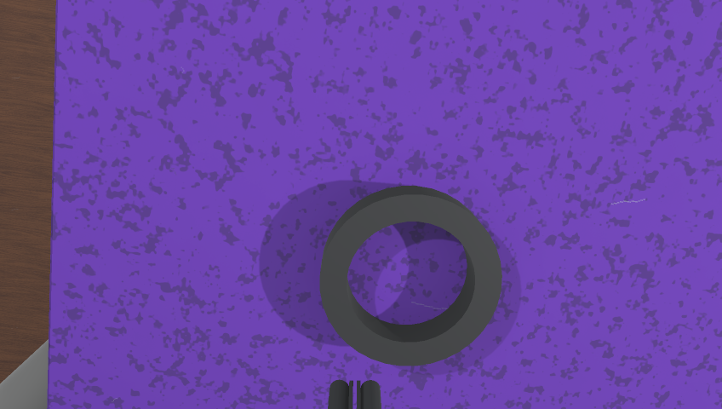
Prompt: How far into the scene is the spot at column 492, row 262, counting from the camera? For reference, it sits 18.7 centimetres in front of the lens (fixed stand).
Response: 18.7 centimetres

